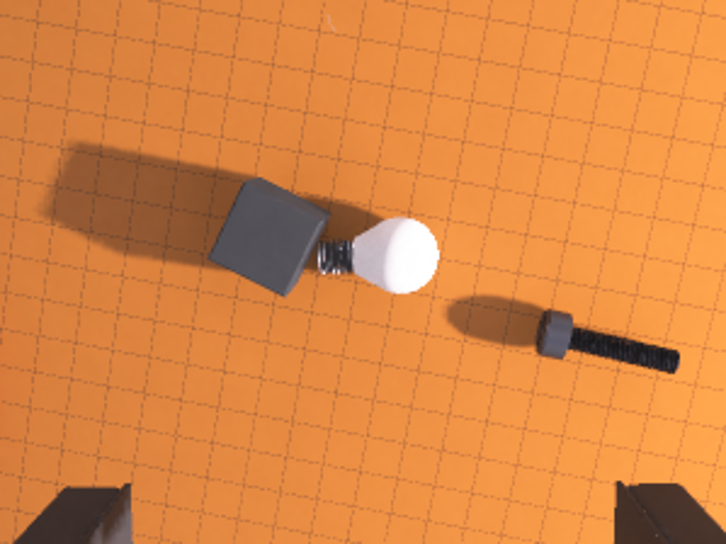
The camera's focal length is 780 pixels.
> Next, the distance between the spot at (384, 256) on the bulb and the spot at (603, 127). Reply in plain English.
Between the spot at (384, 256) on the bulb and the spot at (603, 127), the distance is 101 millimeters.
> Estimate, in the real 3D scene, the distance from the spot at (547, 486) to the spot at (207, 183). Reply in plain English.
In the real scene, the spot at (547, 486) and the spot at (207, 183) are separated by 190 millimeters, point to point.
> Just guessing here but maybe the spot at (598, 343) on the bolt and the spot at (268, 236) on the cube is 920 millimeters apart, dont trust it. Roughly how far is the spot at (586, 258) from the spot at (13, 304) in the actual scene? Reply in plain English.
A straight line from the spot at (586, 258) to the spot at (13, 304) would be 239 millimeters long.
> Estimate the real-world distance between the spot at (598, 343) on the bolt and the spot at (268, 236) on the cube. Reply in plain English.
Taking depth into account, the spot at (598, 343) on the bolt and the spot at (268, 236) on the cube are 134 millimeters apart.
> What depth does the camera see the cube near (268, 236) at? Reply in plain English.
The cube near (268, 236) is at a depth of 286 millimeters.
